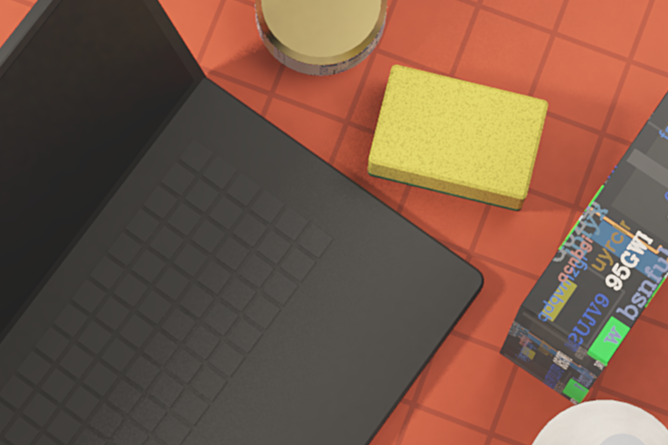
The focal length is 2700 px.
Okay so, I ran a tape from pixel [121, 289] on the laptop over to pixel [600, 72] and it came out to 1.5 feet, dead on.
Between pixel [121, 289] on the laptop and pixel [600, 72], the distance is 1.5 feet.
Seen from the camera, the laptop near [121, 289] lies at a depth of 7.5 feet.
